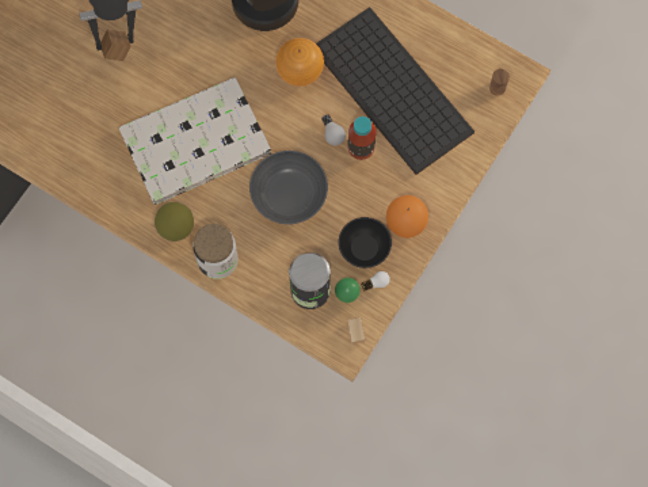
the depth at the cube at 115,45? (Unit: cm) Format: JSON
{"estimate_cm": 234}
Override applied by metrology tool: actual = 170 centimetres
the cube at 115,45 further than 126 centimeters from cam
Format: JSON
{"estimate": true}
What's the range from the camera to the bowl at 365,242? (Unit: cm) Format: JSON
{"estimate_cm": 172}
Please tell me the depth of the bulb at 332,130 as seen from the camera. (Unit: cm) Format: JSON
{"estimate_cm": 174}
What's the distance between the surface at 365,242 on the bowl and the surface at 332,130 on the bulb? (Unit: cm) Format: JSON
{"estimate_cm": 15}
